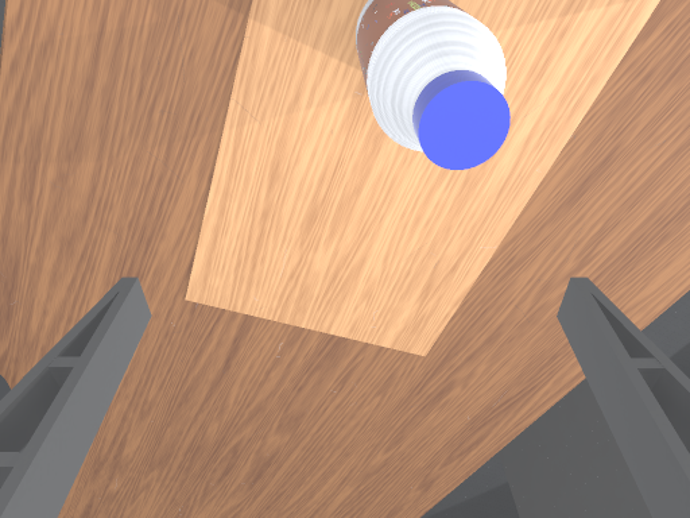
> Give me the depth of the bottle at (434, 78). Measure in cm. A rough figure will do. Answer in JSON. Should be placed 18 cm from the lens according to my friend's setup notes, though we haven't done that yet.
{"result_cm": 16}
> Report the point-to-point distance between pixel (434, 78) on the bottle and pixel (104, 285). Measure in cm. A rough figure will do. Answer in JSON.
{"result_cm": 32}
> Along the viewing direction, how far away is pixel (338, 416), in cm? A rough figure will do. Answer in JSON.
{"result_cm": 48}
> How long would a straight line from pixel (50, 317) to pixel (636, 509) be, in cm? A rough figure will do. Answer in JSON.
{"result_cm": 157}
